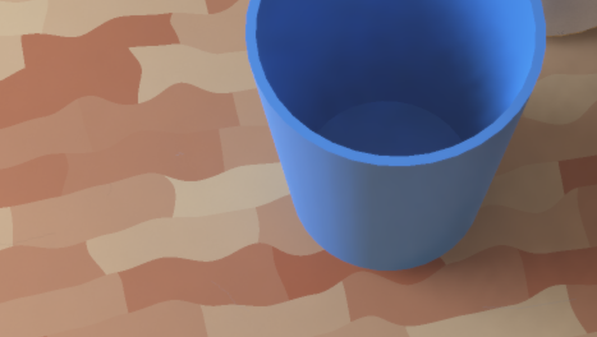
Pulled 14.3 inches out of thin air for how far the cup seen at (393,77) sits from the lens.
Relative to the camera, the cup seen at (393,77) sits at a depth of 39.1 inches.
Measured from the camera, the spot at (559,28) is 39.7 inches away.
